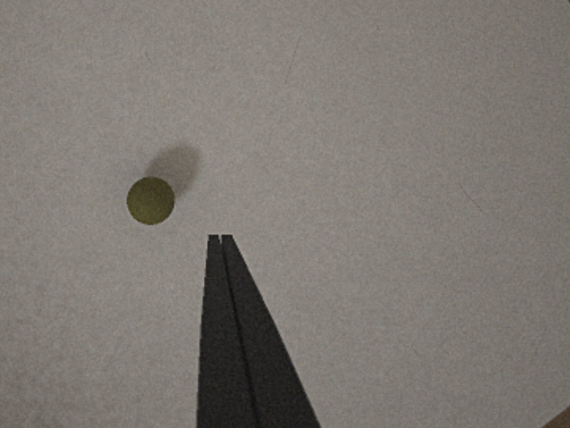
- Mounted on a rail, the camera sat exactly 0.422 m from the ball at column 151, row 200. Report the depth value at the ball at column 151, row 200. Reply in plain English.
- The ball at column 151, row 200 sits 0.422 m from the camera.
